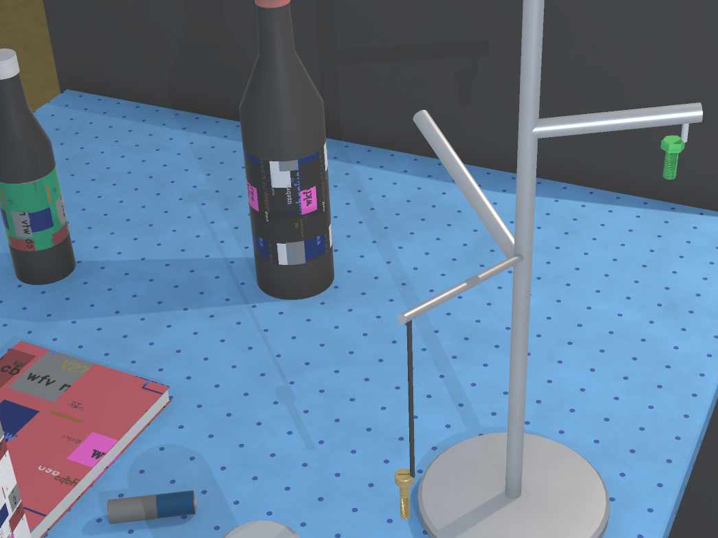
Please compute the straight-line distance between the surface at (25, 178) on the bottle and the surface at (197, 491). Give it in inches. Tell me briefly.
It comes to 14.5 inches.

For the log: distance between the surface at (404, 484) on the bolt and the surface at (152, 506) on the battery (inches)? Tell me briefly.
Estimated: 10.5 inches.

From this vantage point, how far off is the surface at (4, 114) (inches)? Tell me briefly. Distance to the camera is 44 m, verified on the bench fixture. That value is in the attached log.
That 44 m doesn't fit this picture. I'd estimate 43.8 inches.

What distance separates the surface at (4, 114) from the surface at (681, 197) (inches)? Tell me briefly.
The distance is about 26.9 inches.

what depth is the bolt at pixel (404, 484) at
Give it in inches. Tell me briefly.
Estimated at 28.7 inches.

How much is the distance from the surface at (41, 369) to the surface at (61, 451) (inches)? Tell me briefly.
About 4.5 inches.

